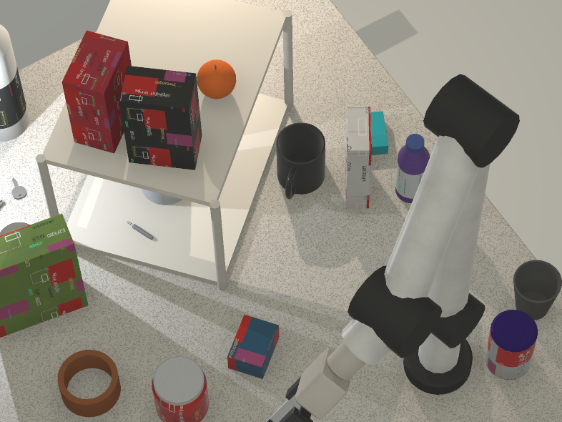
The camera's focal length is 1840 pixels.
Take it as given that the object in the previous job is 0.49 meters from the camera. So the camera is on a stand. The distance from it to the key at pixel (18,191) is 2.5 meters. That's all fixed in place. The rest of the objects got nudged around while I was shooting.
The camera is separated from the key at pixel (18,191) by 2.5 meters.
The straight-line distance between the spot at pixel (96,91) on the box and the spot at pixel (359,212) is 0.47 meters.
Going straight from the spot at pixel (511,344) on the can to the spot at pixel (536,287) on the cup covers 0.15 meters.
